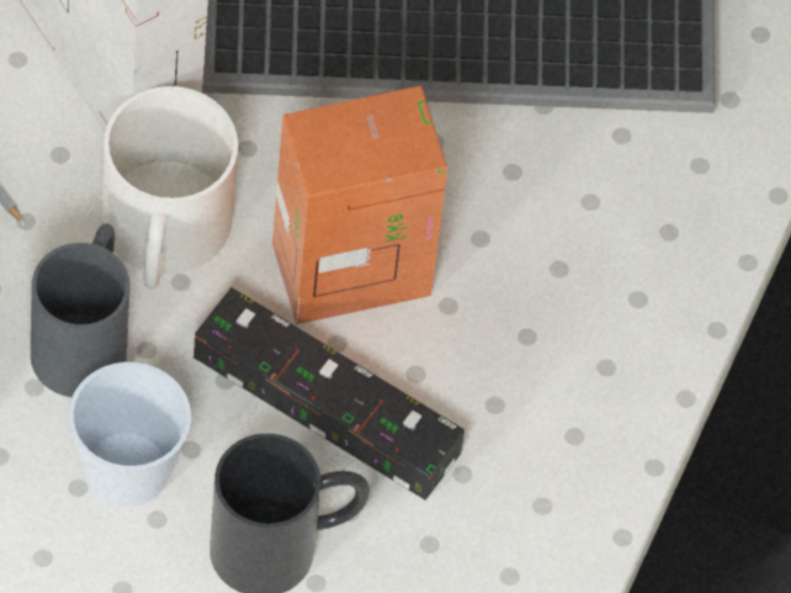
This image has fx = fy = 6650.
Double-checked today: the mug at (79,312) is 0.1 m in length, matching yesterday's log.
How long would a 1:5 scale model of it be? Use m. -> 0.02 m.
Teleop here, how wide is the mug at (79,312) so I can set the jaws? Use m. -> 0.07 m.
